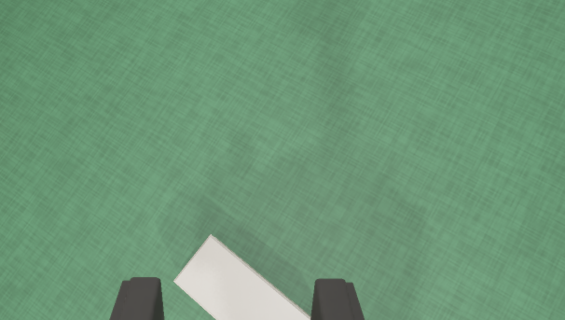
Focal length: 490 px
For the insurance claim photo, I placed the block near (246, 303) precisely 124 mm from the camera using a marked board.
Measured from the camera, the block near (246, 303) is 124 mm away.
